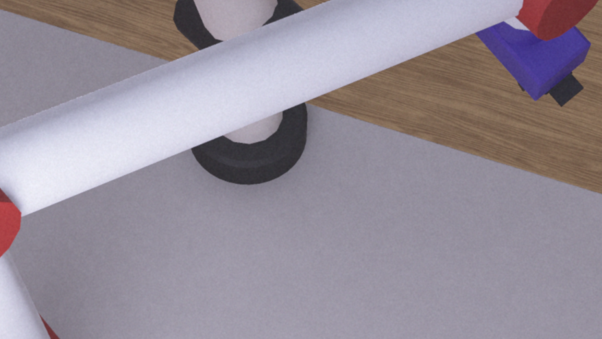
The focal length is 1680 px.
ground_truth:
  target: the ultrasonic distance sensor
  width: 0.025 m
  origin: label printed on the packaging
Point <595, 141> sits 2.28 m from the camera.
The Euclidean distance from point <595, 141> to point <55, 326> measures 1.13 m.
